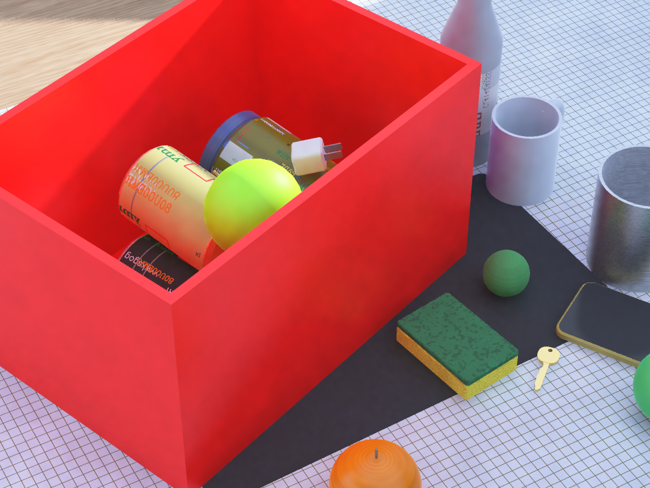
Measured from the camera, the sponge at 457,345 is 139 centimetres away.
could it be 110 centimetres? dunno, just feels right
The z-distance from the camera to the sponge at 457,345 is 139 centimetres.
